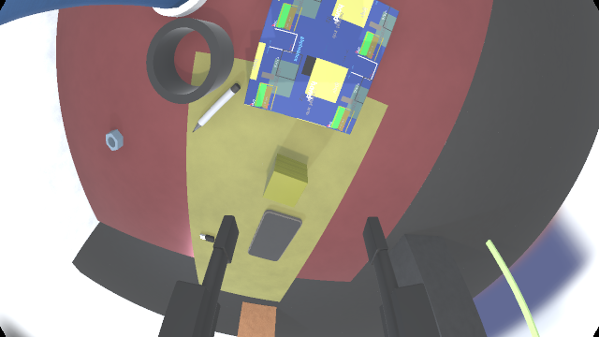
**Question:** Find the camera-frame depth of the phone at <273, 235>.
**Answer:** approximately 14.9 in

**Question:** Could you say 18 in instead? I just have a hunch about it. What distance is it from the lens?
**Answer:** approximately 14.9 in

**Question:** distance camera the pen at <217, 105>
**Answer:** approximately 9.7 in

